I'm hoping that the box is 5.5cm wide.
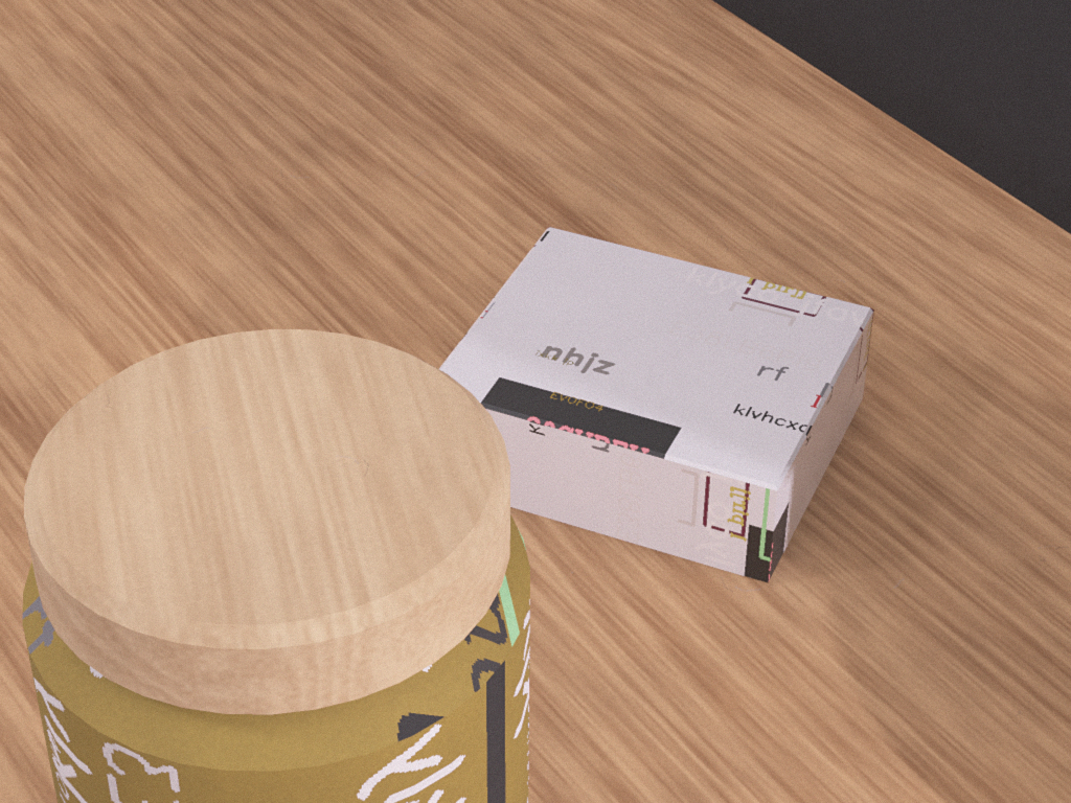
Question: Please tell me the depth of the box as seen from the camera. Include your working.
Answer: True size ≈ 9.0 cm
Endpoints: (462, 339), (835, 450)
Size in pixels = √((835 − 462)² + (450 − 339)²) = 389 px
Focal length ≈ 2170 px
Distance = focal length × true size / size in pixels = 2170 × 9.0 / 389 = 50.2 cm
